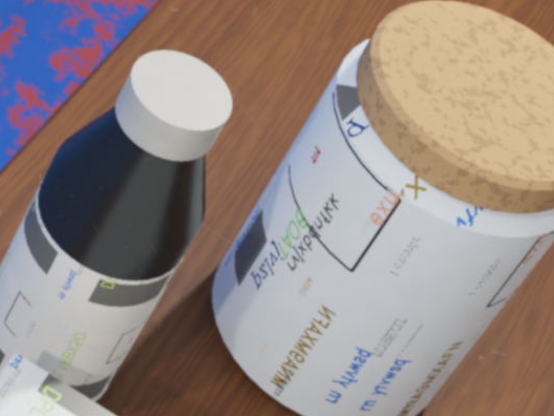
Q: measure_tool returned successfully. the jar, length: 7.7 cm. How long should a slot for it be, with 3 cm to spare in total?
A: It works out to 10.7 cm.
